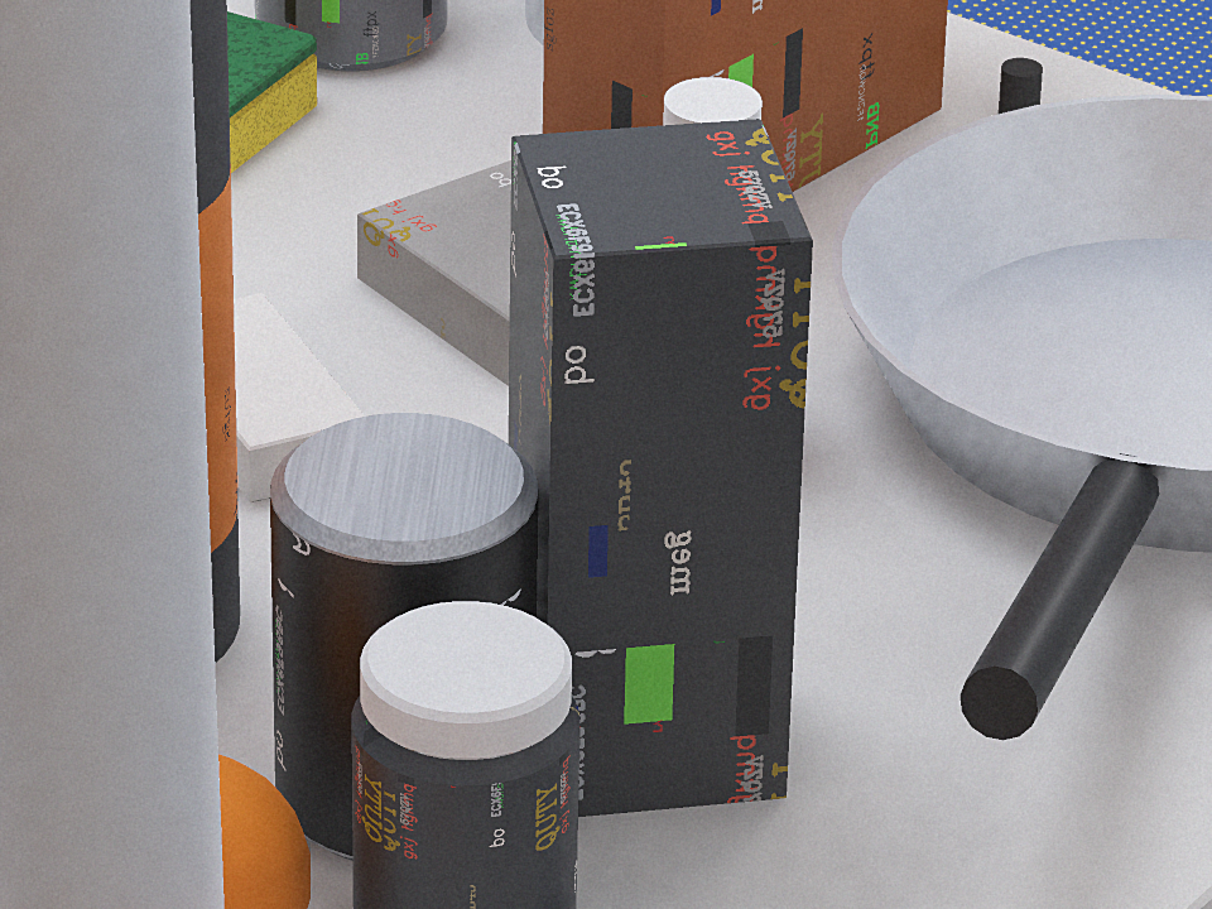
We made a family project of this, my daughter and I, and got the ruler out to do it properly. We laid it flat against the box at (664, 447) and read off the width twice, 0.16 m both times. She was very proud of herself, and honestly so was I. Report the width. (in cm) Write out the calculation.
True span ≈ 16.0 cm (given)
Answer: 16.0 cm
